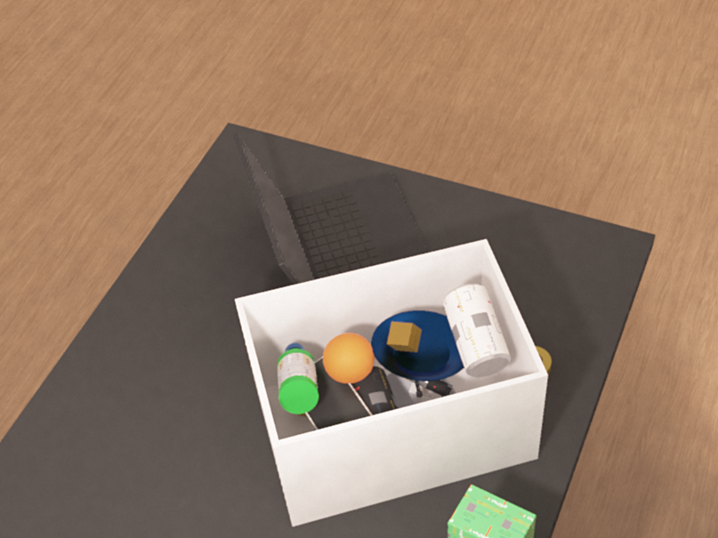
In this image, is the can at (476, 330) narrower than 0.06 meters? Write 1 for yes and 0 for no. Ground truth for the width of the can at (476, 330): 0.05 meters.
1

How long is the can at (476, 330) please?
0.1 meters end to end.

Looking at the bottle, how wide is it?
0.04 meters

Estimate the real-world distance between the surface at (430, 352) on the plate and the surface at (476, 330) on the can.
Straight line: 0.08 meters.

